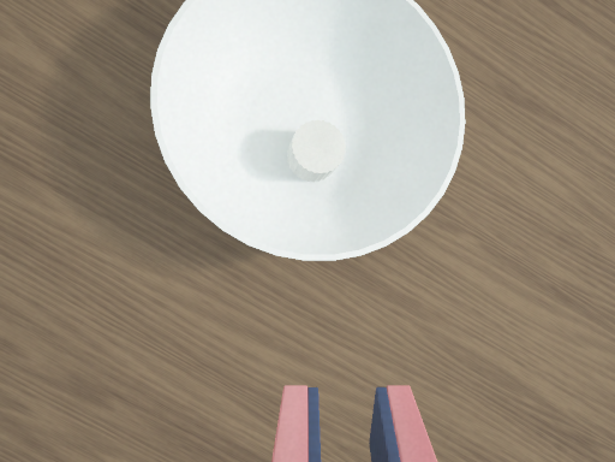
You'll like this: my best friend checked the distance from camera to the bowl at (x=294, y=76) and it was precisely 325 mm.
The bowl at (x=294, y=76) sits 325 mm from the camera.
